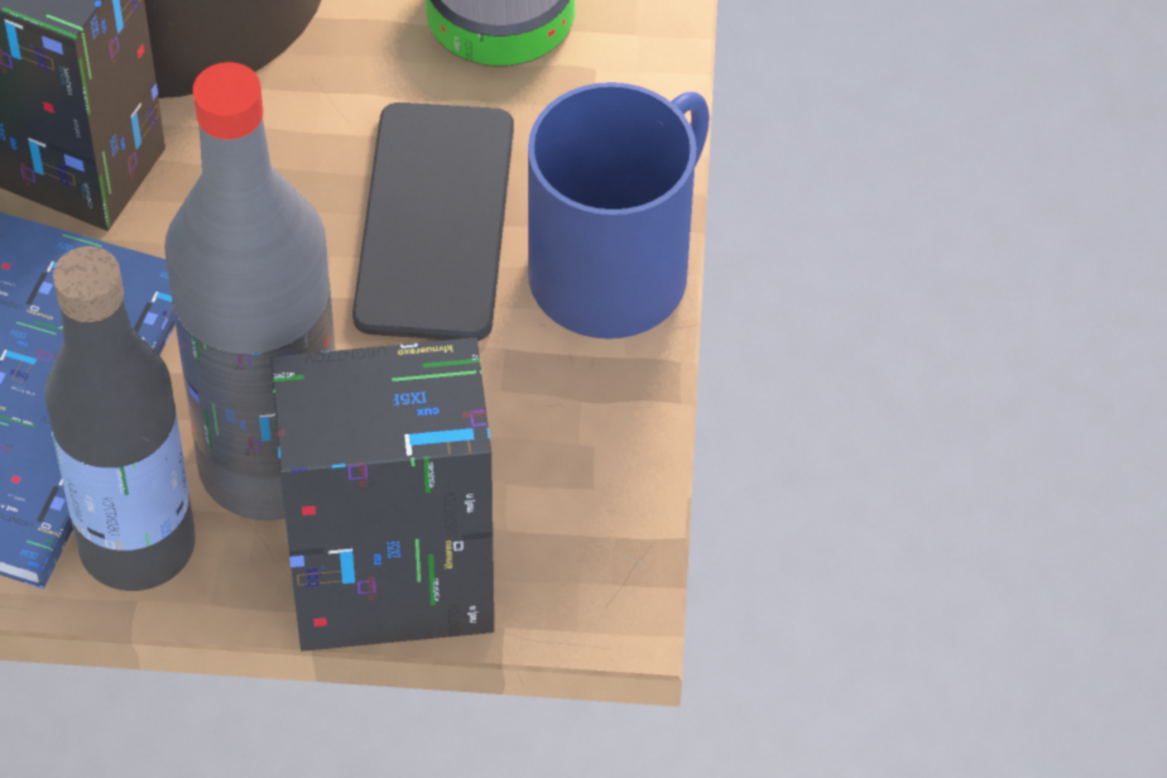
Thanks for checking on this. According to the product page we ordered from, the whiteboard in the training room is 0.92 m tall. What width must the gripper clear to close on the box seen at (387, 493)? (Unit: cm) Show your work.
Distance ≈ 149.5 cm
Endpoints: (284, 504), (491, 484)
Span in pixels = √((491 − 284)² + (504 − 484)²) = 208 px
Focal length ≈ 3240 px
Real span = distance × span in pixels ÷ focal length = 149.5 × 208 ÷ 3240 = 9.6 cm
